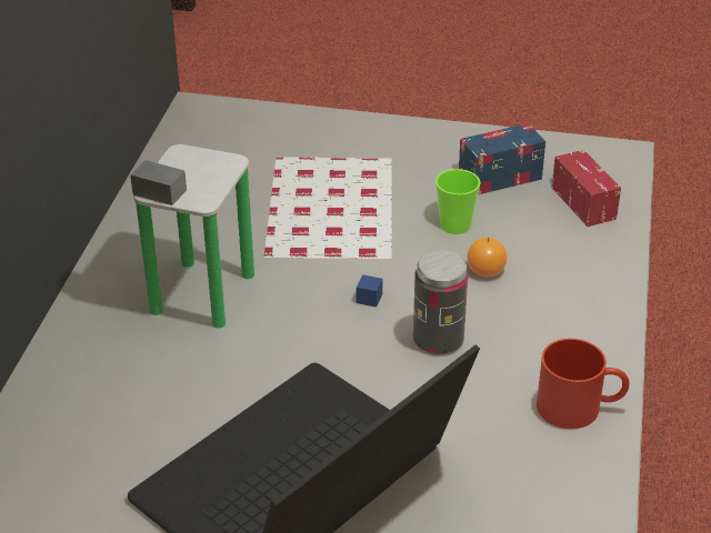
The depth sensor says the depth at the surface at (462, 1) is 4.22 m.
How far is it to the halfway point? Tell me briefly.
That would be 2.11 m.
